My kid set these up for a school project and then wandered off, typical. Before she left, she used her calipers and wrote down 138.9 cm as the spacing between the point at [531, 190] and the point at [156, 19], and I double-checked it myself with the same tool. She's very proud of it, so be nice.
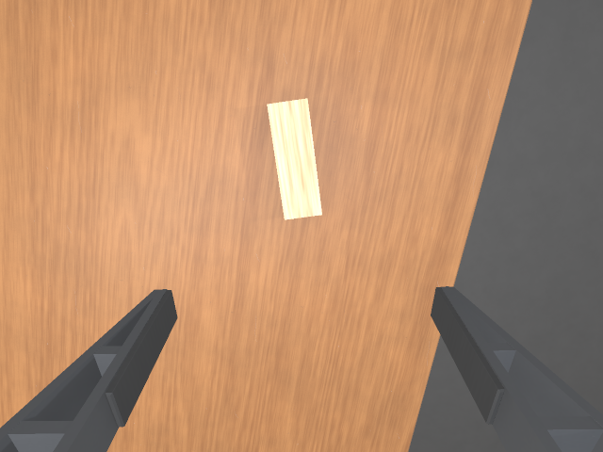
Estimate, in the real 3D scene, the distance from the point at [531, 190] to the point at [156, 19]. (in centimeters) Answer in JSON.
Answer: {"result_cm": 138.9}
